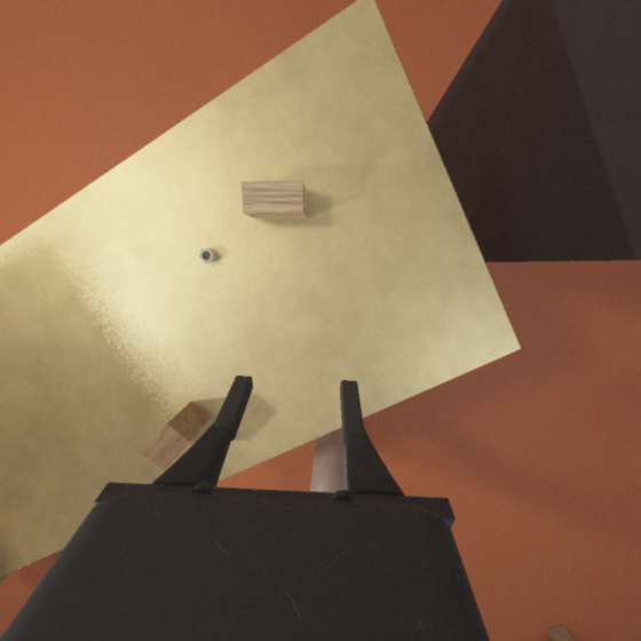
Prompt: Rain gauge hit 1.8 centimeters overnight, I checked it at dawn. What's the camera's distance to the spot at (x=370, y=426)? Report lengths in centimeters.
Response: 143 centimeters

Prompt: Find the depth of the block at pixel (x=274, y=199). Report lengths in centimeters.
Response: 34.2 centimeters

